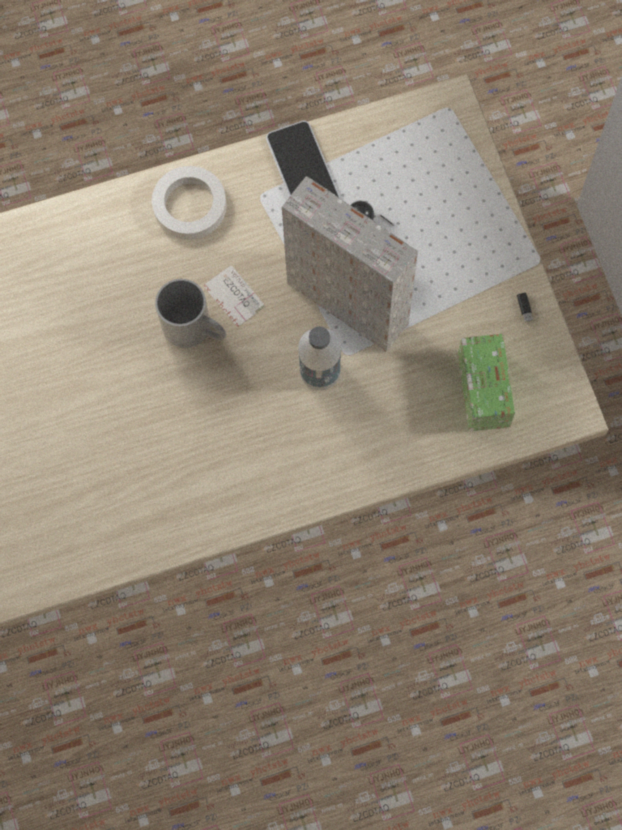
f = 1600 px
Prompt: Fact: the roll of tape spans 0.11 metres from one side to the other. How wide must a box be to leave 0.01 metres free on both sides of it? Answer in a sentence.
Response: It works out to 0.13 metres.

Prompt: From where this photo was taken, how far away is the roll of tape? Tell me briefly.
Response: 2.42 metres from the camera.

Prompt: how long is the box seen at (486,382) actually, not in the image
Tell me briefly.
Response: 0.14 metres end to end.

